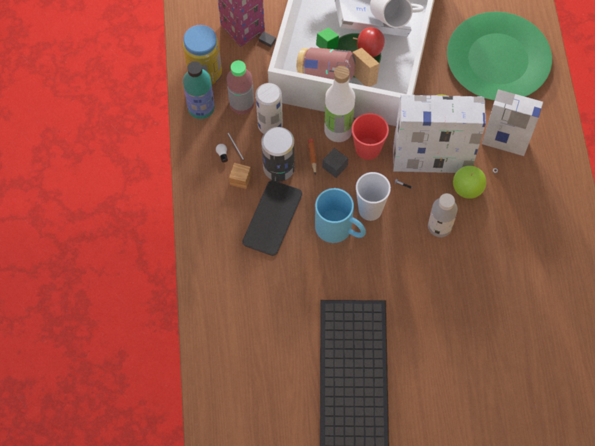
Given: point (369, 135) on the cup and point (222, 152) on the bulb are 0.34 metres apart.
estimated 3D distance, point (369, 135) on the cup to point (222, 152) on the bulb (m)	0.34
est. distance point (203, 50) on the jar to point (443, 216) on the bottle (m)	0.65
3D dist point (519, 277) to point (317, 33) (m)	0.77
